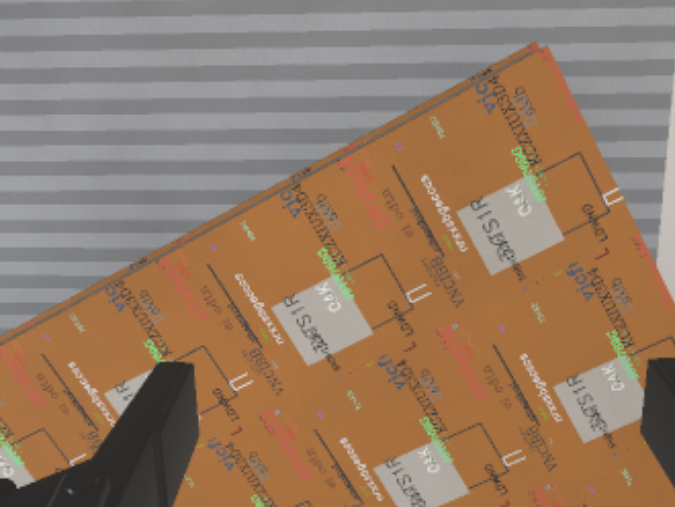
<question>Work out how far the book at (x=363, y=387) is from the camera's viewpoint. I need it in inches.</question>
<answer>I'd say 8.6in.</answer>
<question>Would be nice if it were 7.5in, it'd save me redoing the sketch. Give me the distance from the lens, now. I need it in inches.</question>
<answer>I'd estimate 8.6in.</answer>
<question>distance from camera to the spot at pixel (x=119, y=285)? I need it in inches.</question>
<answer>8.5in from the camera.</answer>
